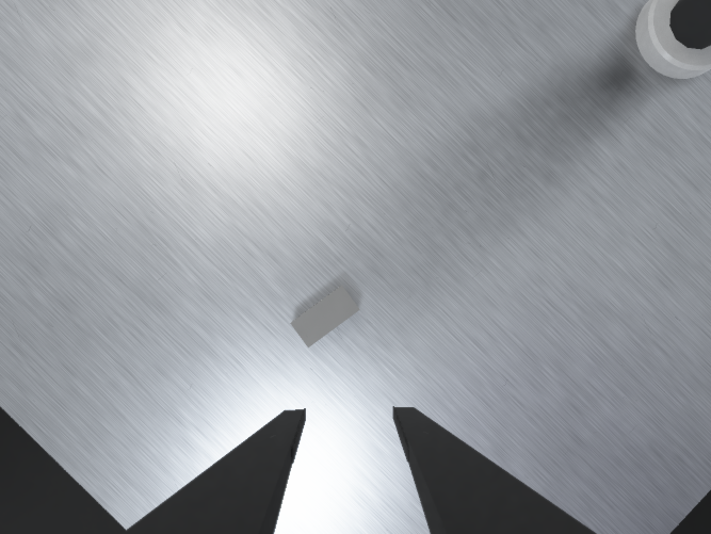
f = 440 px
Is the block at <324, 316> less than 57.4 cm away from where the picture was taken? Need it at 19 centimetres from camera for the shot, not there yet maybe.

Yep

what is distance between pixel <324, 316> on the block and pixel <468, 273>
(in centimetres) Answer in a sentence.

Pixel <324, 316> on the block and pixel <468, 273> are 14.4 cm apart.

